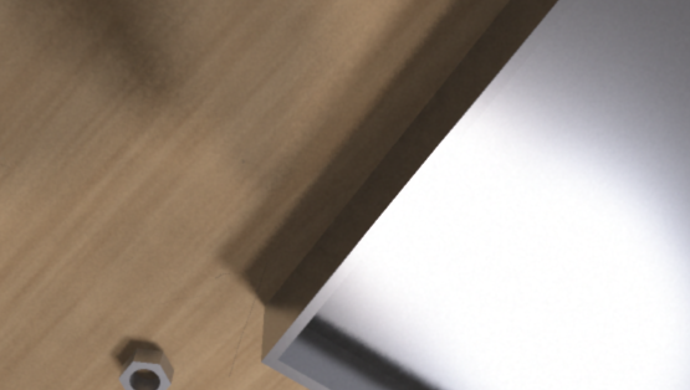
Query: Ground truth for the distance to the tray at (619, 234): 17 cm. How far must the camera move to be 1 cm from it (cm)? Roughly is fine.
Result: 16 cm
